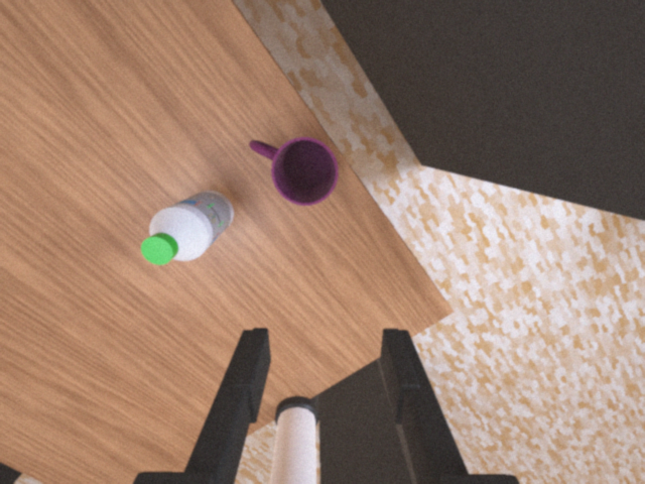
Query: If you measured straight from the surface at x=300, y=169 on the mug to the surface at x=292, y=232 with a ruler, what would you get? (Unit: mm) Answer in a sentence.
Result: The surface at x=300, y=169 on the mug and the surface at x=292, y=232 are 98mm apart.
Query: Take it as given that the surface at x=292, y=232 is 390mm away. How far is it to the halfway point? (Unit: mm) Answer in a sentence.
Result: Going by the figure you gave, it's 195mm.
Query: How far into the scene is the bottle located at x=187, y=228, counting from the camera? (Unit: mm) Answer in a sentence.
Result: The depth of the bottle located at x=187, y=228 is 266mm.
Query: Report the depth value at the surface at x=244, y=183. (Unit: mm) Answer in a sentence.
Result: In camera coordinates, the surface at x=244, y=183 has a depth of 363mm.
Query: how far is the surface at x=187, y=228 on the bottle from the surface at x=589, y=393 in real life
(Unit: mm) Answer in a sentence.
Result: The straight-line distance between the surface at x=187, y=228 on the bottle and the surface at x=589, y=393 is 2452mm.
